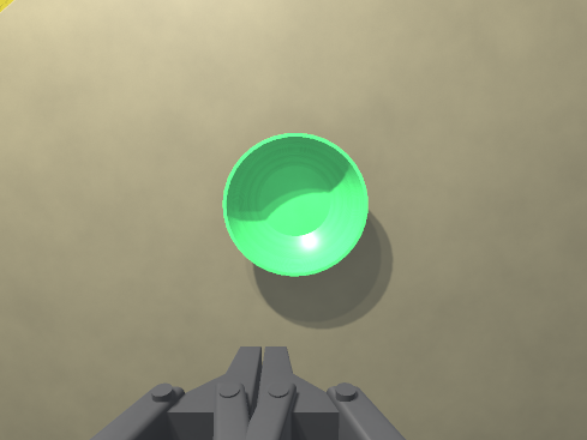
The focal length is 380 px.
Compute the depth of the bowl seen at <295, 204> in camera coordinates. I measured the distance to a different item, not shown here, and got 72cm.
The camera is separated from the bowl seen at <295, 204> by 36cm.
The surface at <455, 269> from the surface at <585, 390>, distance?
The distance from the surface at <455, 269> to the surface at <585, 390> is 20cm.
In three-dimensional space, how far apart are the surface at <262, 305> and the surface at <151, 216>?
The segment joining the surface at <262, 305> and the surface at <151, 216> has a length of 14cm.
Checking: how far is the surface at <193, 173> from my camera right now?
The camera is separated from the surface at <193, 173> by 36cm.
